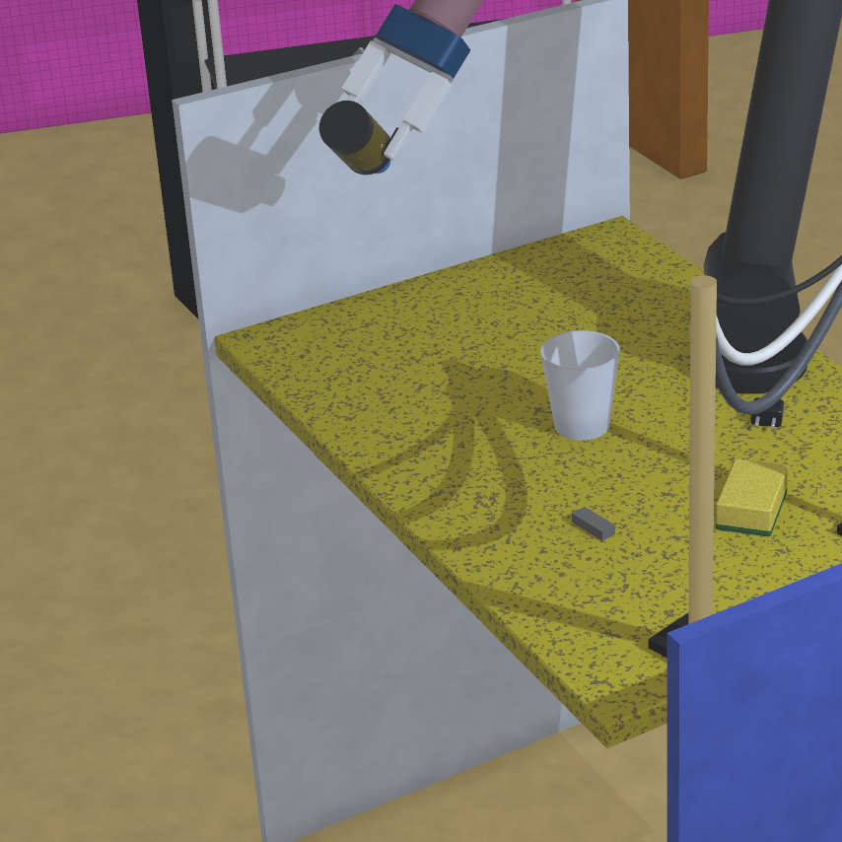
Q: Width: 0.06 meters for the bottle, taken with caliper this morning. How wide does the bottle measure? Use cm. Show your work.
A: True size ≈ 6.0 cm, as given
Answer: 6.0 cm
